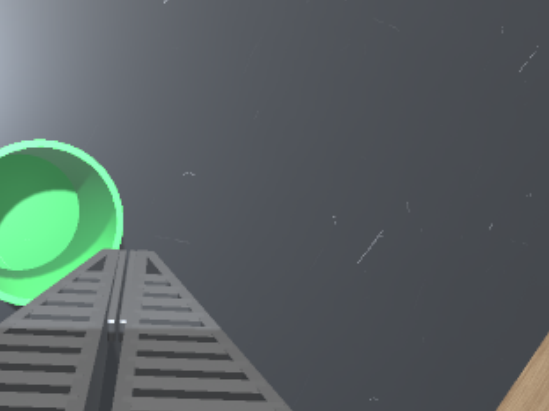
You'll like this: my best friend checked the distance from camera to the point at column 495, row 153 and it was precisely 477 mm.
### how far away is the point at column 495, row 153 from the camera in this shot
477 mm

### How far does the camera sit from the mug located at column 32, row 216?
~278 mm

